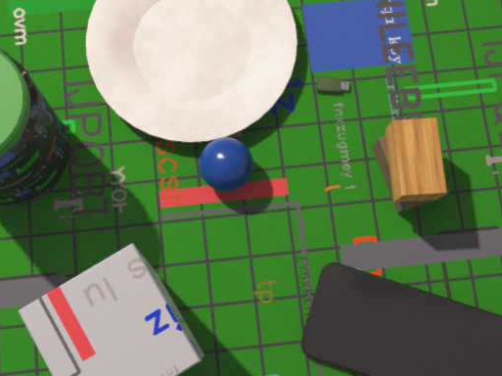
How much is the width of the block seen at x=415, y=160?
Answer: ~3.8 centimeters
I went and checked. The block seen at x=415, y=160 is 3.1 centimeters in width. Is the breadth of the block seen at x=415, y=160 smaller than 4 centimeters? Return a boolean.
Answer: True
